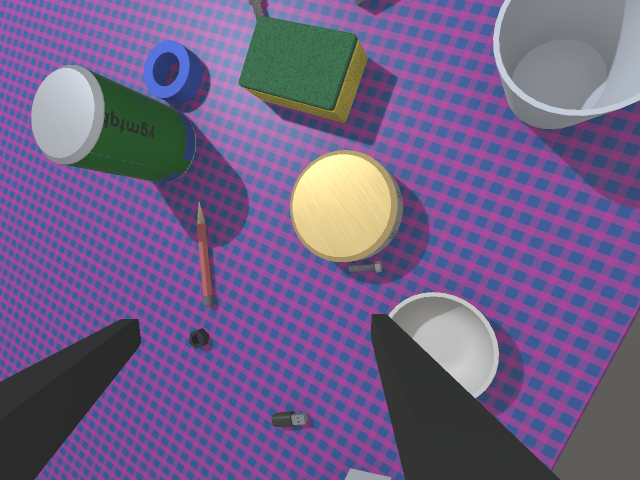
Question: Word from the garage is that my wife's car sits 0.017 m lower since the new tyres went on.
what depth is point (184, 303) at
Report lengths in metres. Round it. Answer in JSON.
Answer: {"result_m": 0.38}

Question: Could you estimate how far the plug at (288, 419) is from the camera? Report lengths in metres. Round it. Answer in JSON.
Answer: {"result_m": 0.33}

